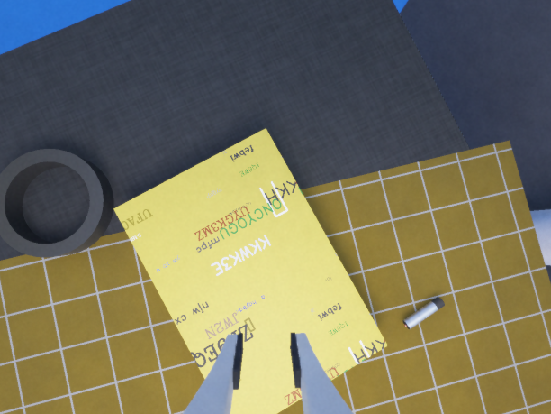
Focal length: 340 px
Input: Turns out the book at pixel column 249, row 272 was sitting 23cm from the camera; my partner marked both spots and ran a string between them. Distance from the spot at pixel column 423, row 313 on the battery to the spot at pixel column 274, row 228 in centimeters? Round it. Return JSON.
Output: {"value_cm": 13}
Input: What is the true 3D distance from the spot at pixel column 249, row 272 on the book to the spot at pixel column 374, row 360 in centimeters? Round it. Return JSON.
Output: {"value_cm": 12}
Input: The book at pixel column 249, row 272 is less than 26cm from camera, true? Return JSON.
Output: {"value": true}
